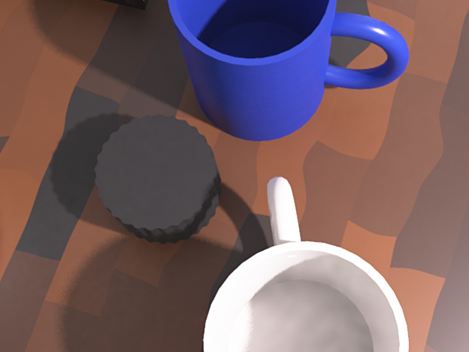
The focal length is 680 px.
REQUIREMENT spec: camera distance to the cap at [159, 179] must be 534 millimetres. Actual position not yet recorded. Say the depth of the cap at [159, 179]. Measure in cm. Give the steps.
True size ≈ 5.6 cm
Opposite edges: (116, 218), (205, 137)
Size in pixels = sqrt((205 - 116)^2 + (218 - 137)^2) = 120 px
Depth = focal length * true size / size in pixels = 680 * 5.6 / 120 = 31.7 cm
